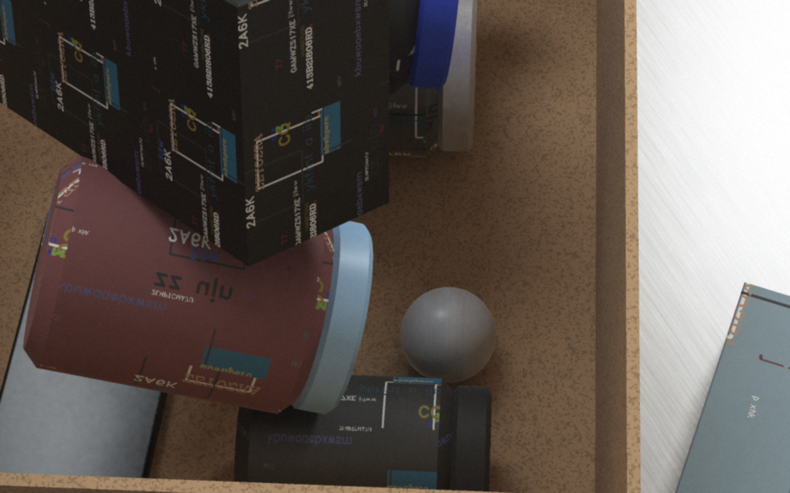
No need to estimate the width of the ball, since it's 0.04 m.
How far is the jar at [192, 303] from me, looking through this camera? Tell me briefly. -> The depth is 0.752 m.
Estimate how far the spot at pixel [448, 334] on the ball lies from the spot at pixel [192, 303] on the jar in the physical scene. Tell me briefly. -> I get 0.148 m.
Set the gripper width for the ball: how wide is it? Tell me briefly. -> 0.04 m
